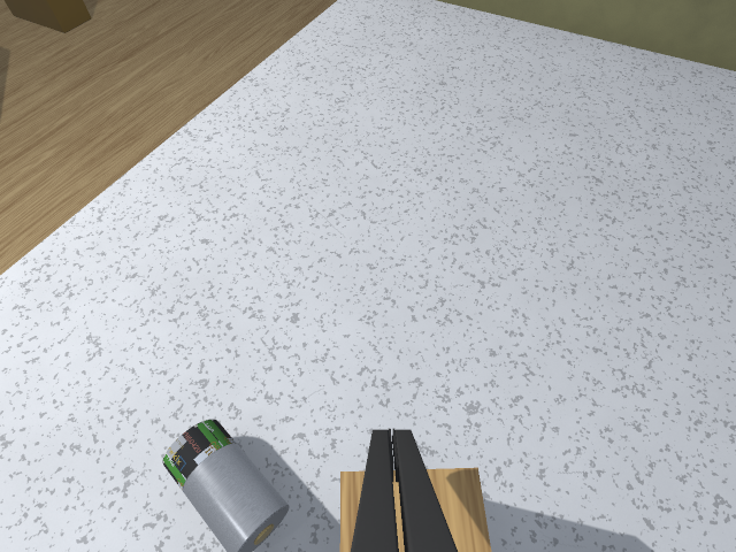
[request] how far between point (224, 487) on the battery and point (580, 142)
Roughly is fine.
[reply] approximately 40 centimetres
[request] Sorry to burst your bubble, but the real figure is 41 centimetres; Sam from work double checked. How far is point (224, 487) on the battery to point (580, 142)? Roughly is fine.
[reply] 41 centimetres
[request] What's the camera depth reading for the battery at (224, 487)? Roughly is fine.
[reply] approximately 22 centimetres
